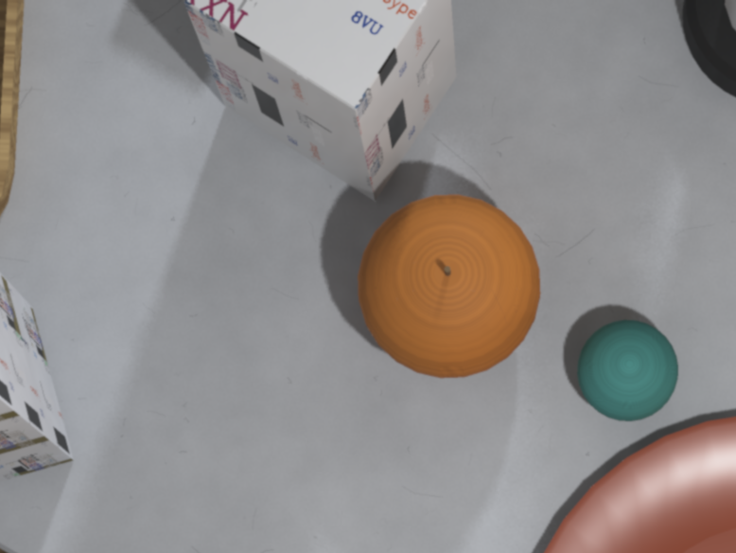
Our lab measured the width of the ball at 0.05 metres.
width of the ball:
0.05 metres.
